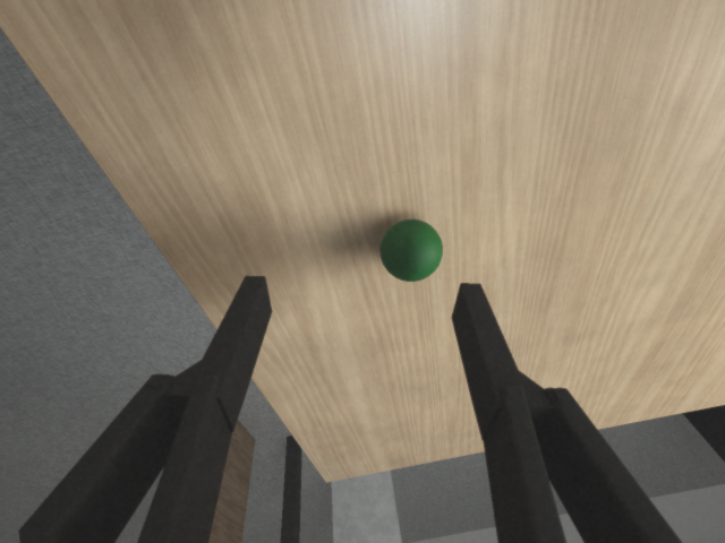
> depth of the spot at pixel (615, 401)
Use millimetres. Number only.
426
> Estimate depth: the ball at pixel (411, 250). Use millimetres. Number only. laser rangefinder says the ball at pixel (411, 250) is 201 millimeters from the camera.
201
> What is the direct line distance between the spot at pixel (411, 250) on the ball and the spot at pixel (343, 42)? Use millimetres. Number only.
110
